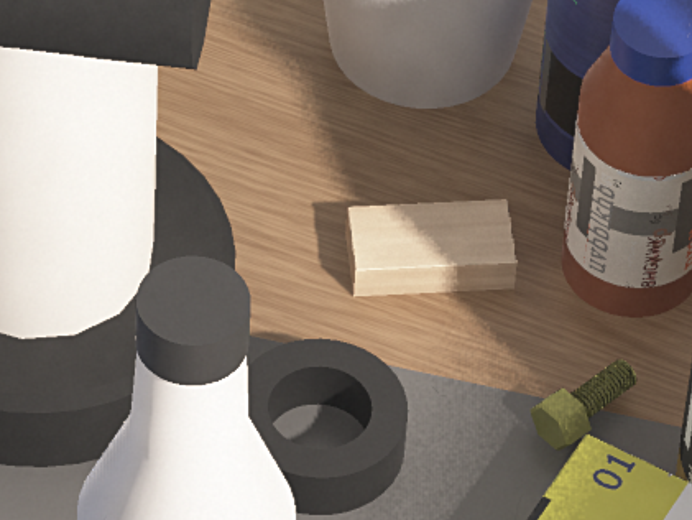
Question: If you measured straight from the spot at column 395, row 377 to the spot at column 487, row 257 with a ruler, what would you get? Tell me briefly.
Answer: Approximately 6 centimeters.

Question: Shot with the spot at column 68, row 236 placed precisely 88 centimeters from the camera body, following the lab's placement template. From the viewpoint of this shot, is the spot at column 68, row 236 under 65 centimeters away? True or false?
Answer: False

